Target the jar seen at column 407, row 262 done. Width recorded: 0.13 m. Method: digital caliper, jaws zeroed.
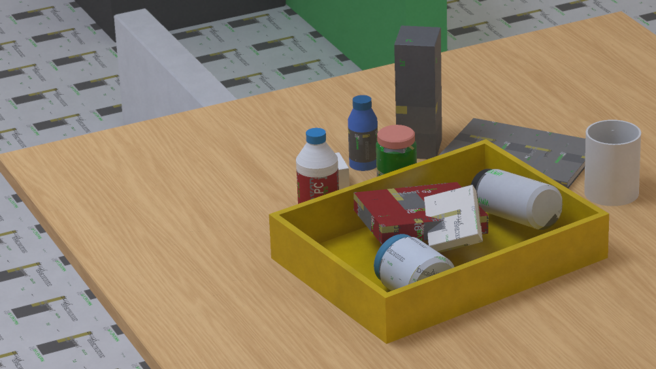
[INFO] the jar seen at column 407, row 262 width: 0.13 m
